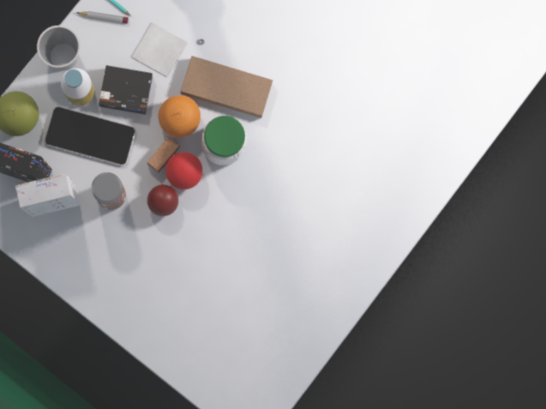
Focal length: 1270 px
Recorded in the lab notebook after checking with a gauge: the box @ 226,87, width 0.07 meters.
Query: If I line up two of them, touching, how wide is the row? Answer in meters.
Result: 0.14 meters
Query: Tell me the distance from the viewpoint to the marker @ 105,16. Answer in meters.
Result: 2.26 meters
